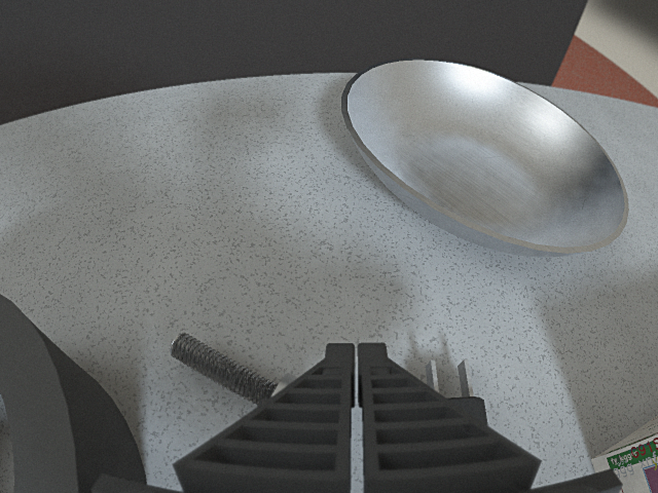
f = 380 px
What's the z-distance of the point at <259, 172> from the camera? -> 19.3 centimetres.
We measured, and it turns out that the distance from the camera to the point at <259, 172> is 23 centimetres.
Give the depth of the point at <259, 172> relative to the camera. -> 23 centimetres.
